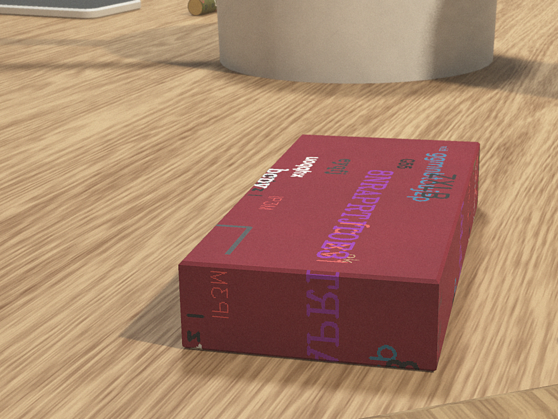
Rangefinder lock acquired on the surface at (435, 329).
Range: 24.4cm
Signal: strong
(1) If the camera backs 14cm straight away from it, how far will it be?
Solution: 38.4cm.
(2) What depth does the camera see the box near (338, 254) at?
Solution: 25.8cm.
